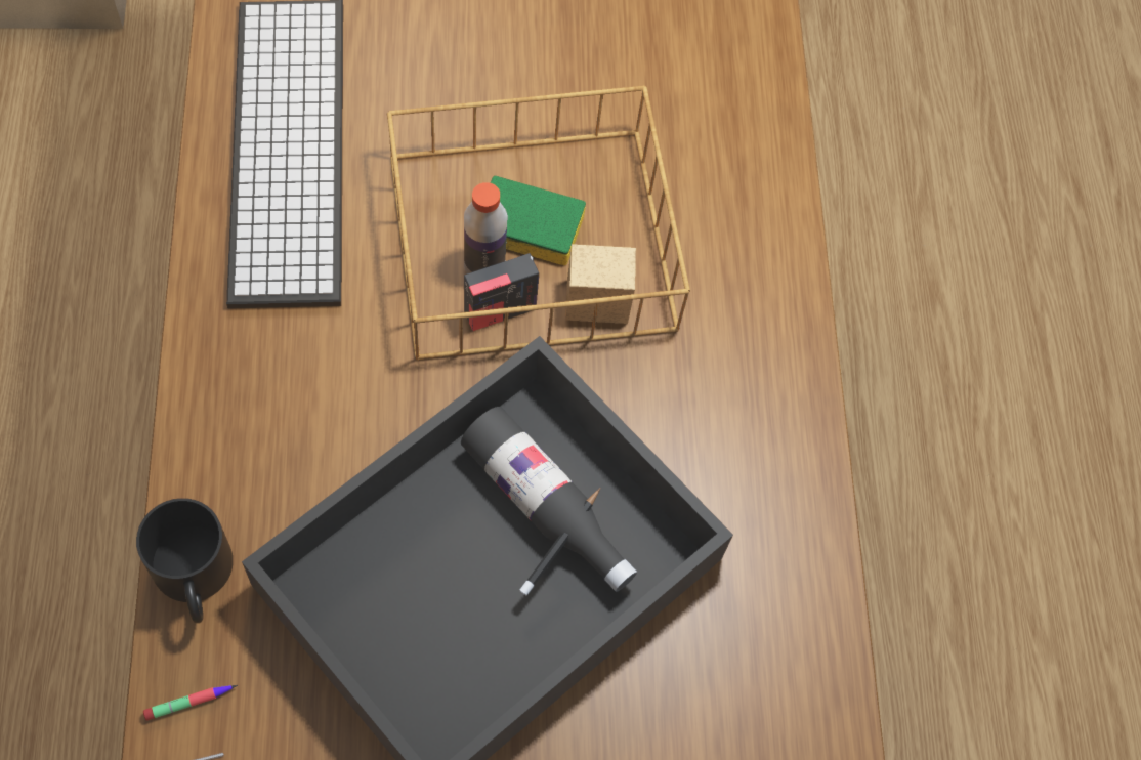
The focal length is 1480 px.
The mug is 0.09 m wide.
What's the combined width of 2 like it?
0.18 m.
